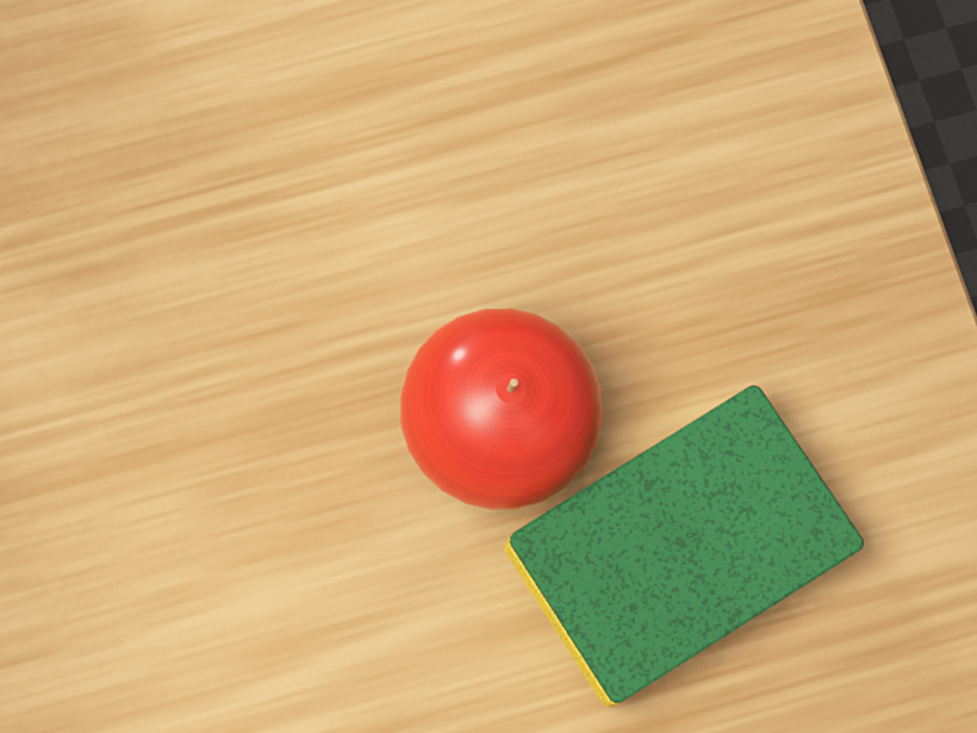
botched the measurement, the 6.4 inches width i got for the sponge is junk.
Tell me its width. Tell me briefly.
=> About 2.7 inches.
